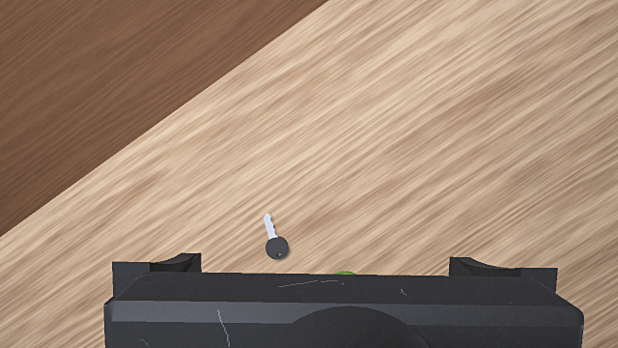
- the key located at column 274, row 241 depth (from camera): 351 mm.
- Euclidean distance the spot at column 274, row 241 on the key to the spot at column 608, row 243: 292 mm.
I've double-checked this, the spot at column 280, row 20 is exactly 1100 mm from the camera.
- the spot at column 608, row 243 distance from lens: 363 mm.
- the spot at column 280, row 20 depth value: 1100 mm.
